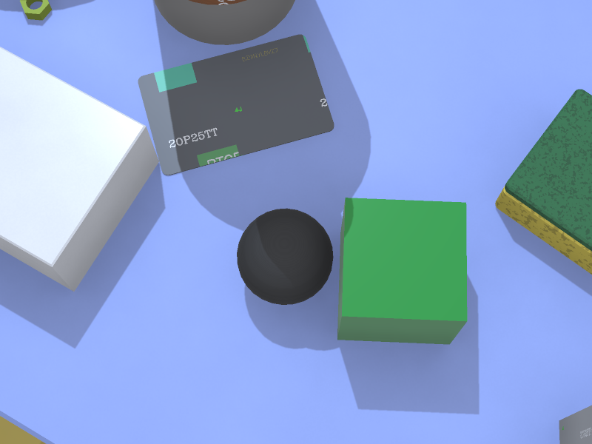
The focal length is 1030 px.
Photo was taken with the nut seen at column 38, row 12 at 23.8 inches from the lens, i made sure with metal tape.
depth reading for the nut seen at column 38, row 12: 23.8 inches.
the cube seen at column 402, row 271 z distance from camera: 19.8 inches.
